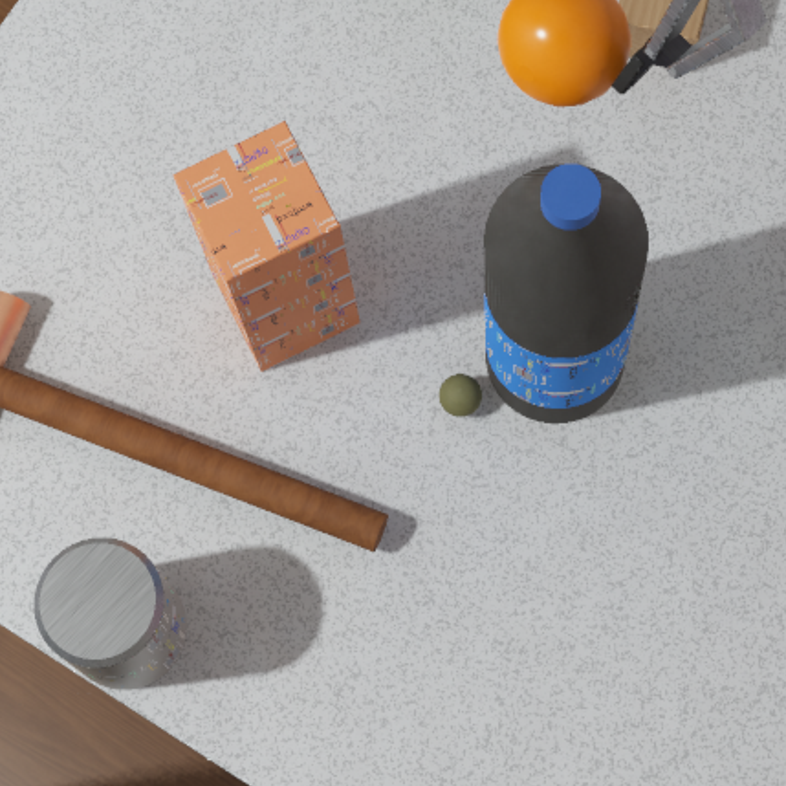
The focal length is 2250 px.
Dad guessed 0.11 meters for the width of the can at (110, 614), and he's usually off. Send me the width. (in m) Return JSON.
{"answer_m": 0.07}

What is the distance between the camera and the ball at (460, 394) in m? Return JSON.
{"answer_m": 1.39}

